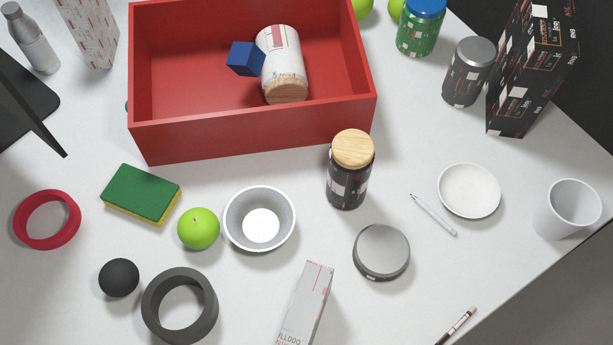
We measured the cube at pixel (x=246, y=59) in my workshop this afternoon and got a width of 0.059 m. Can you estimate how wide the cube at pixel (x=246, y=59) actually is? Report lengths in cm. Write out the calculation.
Real size ≈ 5.9 cm (your figure)
So the width is 5.9 cm.
